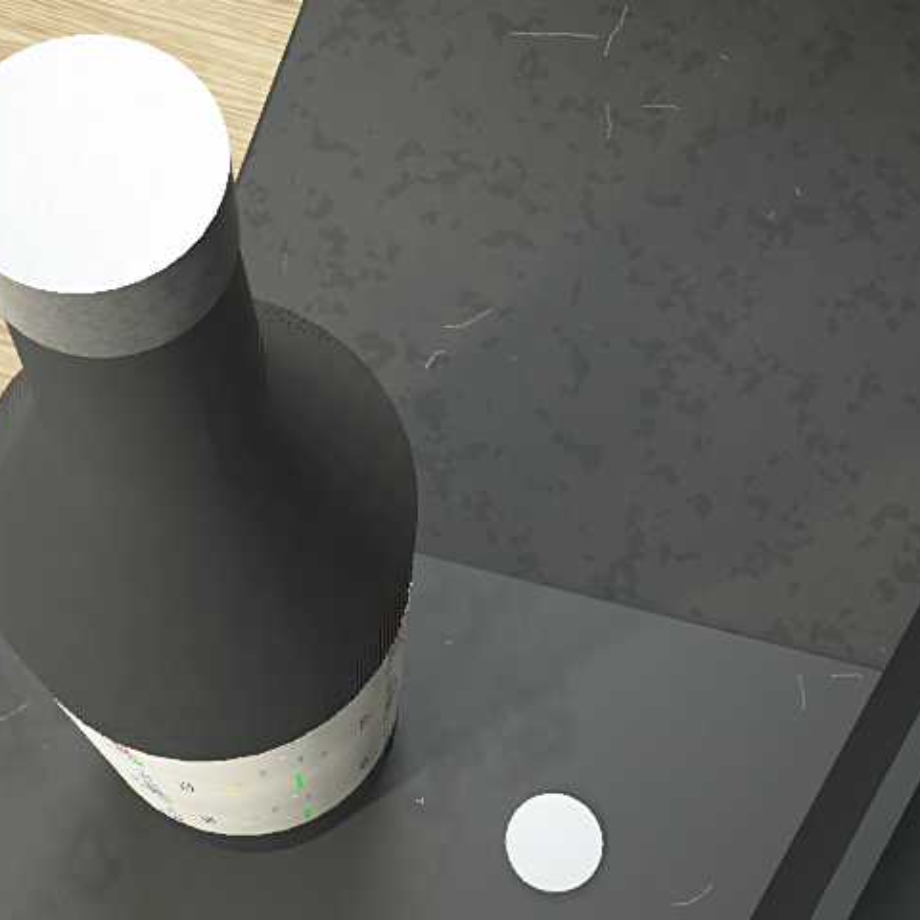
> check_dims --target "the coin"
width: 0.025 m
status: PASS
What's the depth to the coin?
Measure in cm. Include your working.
Physical span: about 2.5 cm (as stated)
Edge pixels: (506, 843), (602, 843)
Apparent span = 602 - 506 = 96 px
Focal length: about 1710 px
Distance = focal length * physical span / apparent span = 1710 * 2.5 / 96 = 44.5 cm
